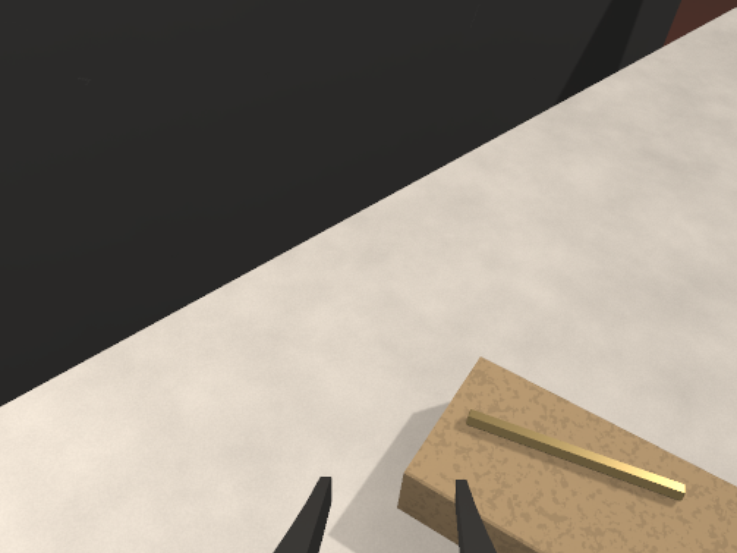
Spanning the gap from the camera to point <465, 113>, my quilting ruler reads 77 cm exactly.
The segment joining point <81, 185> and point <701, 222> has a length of 46 cm.
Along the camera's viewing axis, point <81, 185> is 47.1 cm out.
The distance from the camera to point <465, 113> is 77 cm.
